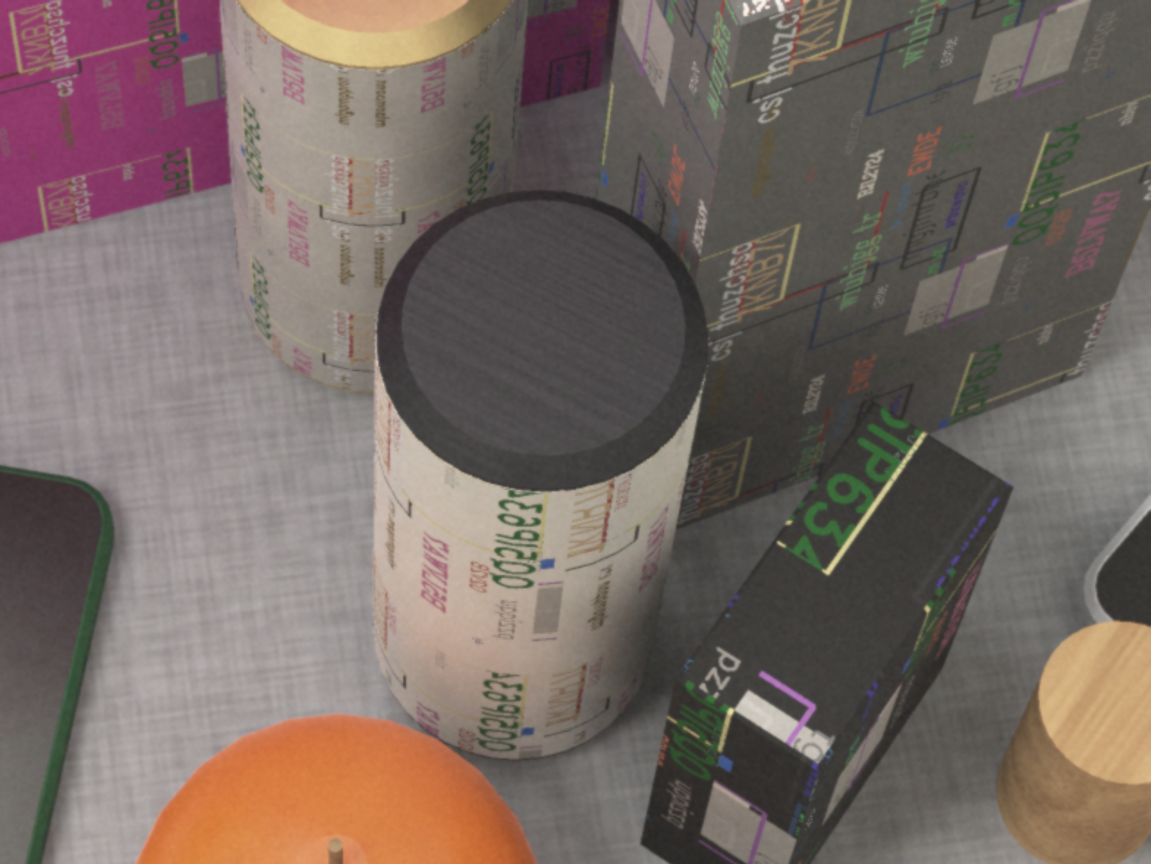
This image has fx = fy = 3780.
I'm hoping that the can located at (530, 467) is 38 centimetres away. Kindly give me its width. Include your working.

Distance from the camera ~ 62.3 cm
Edges: (374, 472), (684, 478)
Apparent size = sqrt((684 - 374)**2 + (478 - 472)**2) = 310 px
True size = distance from the camera * apparent size / focal length = 62.3 * 310 / 3780 = 5.1 cm
